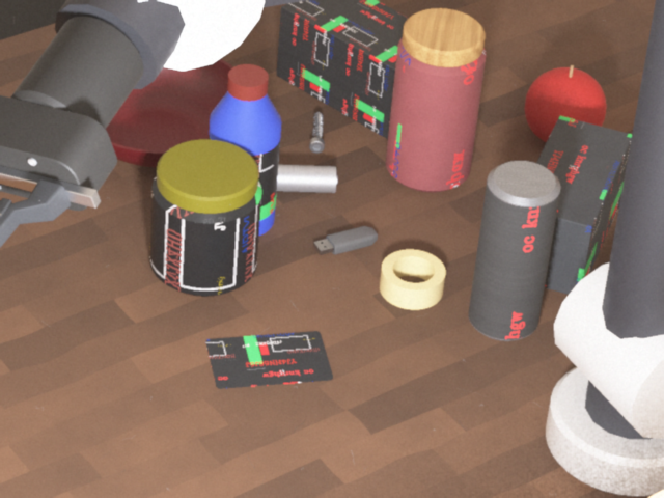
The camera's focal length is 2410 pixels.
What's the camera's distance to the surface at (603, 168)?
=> 1.85 m
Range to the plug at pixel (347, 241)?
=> 1.86 m
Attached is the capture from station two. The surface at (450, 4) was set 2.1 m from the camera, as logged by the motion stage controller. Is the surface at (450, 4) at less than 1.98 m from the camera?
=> Nope
